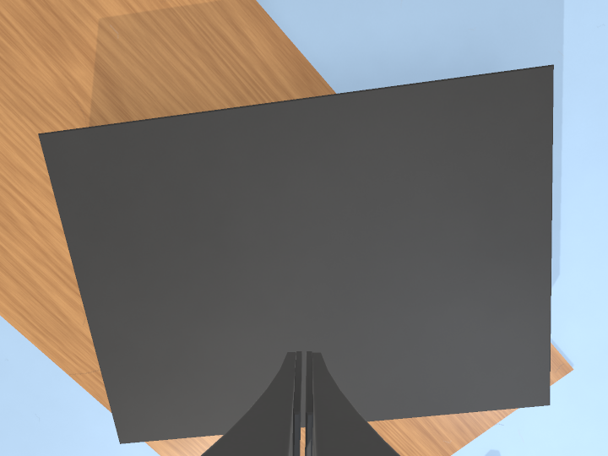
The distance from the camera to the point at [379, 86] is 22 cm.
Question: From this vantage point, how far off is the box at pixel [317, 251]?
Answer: It's 20 cm away.

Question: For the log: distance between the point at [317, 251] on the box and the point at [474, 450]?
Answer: 19 cm

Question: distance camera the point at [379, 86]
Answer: That's 22 cm.

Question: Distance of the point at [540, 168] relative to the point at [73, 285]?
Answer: 27 cm

